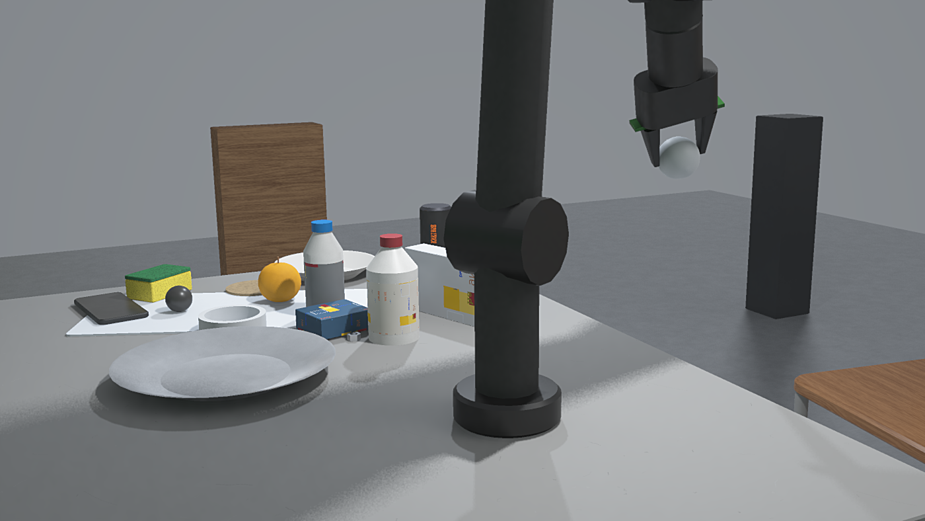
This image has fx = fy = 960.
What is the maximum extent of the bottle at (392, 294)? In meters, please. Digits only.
0.15
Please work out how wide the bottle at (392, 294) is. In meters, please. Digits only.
0.07
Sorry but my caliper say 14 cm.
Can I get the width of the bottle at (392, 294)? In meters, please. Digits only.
0.14
